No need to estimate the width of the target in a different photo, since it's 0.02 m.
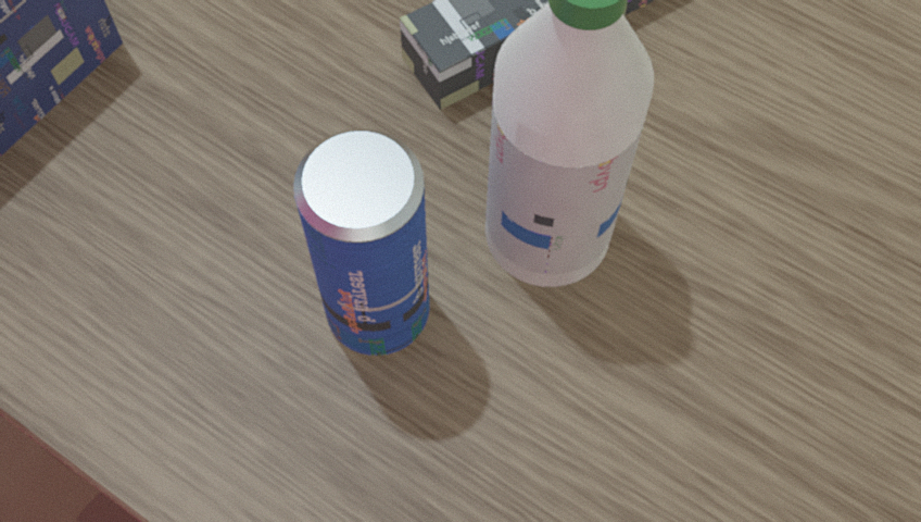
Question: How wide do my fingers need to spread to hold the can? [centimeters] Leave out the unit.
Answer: 5.1

